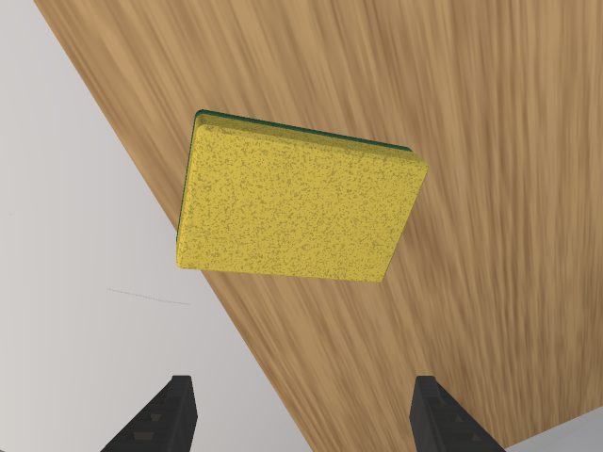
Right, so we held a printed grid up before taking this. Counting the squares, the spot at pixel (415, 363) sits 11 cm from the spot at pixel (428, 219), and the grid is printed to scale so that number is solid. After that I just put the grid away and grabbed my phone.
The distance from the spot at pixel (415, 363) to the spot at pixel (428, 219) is 11 cm.
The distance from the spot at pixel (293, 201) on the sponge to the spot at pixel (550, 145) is 14.1 cm.
